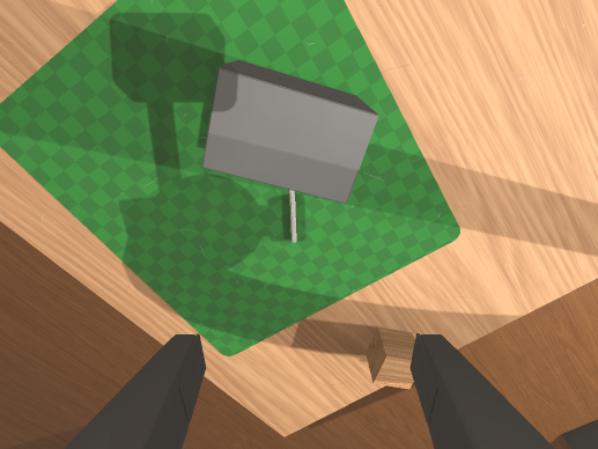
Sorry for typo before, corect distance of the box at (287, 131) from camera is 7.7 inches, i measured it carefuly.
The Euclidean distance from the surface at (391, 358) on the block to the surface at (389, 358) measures 0.1 inches.
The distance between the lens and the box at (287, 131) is 7.7 inches.
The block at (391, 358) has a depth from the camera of 13.3 inches.
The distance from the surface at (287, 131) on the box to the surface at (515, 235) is 9.8 inches.
